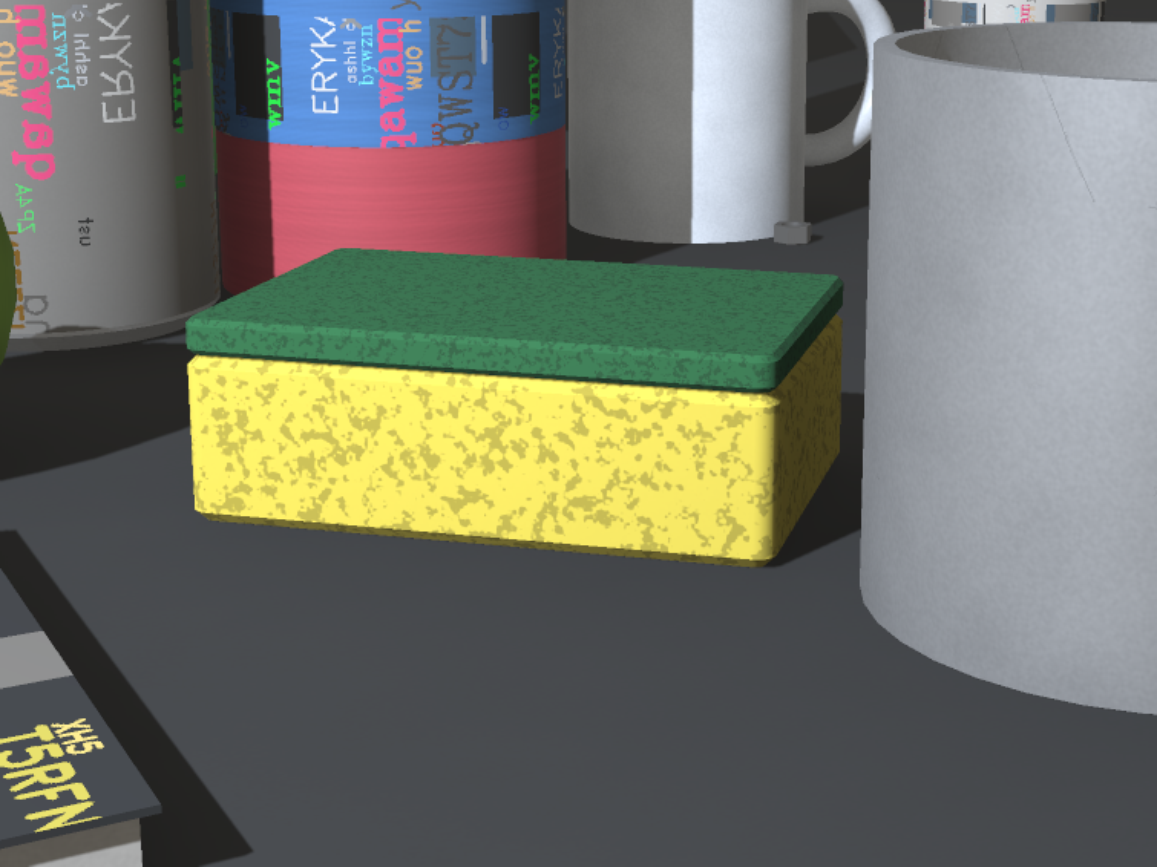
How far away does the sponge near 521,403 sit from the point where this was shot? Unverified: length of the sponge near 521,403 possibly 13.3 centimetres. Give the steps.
Physical span ≈ 11.2 cm
Endpoints: (188, 387), (838, 423)
Span in pixels = sqrt((838 - 188)^2 + (423 - 387)^2) = 651 px
Focal length ≈ 2060 px
Depth = focal length * physical span / span in pixels = 2060 * 11.2 / 651 = 35.4 cm
